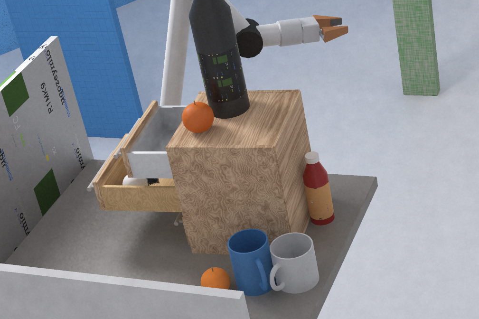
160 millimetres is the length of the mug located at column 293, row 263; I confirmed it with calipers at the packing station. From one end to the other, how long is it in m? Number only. 0.16
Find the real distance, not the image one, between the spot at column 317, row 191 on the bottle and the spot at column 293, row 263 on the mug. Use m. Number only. 0.3
